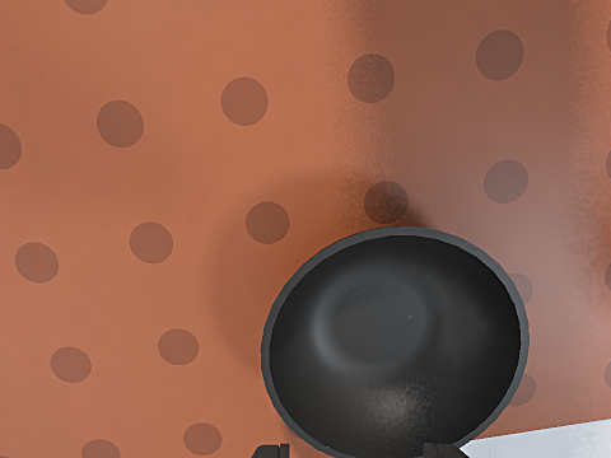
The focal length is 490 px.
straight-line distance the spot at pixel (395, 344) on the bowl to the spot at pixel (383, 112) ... 9 cm
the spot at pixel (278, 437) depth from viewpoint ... 22 cm
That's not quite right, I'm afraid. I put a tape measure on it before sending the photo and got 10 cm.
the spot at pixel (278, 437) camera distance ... 10 cm
